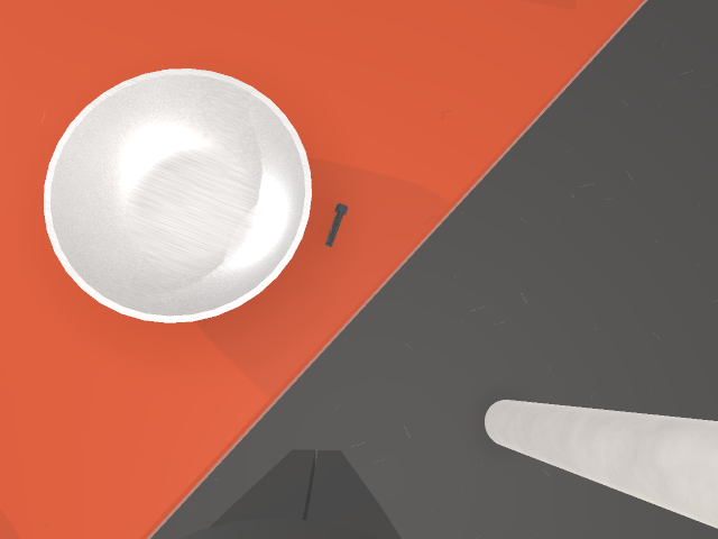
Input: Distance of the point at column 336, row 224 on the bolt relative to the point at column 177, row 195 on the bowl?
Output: Roughly 8 centimetres.
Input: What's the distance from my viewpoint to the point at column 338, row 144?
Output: Roughly 30.6 centimetres.
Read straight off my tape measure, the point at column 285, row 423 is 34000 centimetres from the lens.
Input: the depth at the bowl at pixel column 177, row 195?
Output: Roughly 29.3 centimetres.
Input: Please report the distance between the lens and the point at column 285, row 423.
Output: That 34000 centimetres doesn't fit this picture. I'd estimate 116.1 centimetres.
